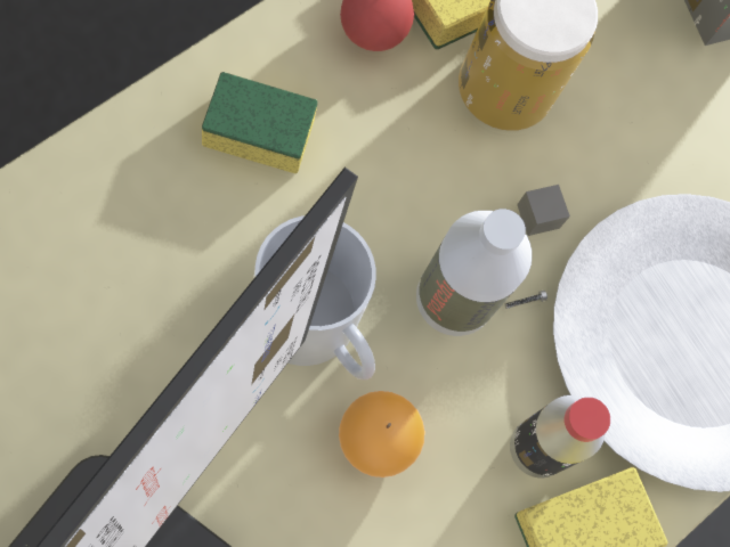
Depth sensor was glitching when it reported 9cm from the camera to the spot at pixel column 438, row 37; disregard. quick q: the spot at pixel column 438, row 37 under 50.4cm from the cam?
no
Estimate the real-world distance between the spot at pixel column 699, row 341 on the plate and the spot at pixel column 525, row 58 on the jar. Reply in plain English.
Looks like 28.5cm.
